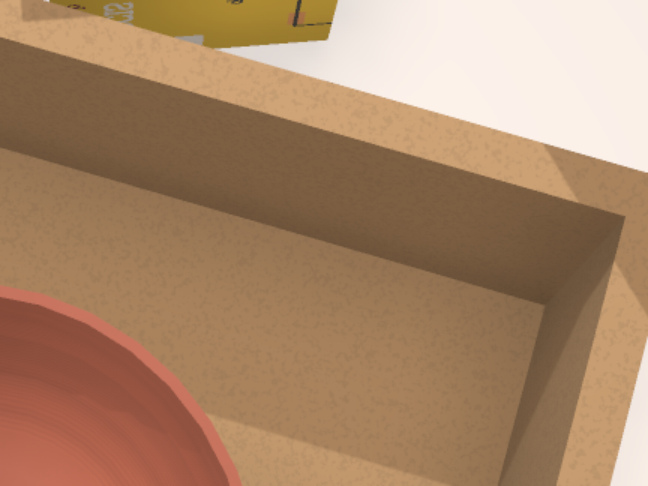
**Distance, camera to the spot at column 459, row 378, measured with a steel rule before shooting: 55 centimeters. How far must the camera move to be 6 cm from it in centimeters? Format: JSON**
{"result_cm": 49}

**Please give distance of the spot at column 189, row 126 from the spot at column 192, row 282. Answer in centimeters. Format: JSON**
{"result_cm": 7.1}

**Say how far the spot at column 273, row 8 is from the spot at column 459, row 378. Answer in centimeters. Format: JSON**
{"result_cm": 10.4}

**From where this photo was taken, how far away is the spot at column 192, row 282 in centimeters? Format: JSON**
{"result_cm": 55}

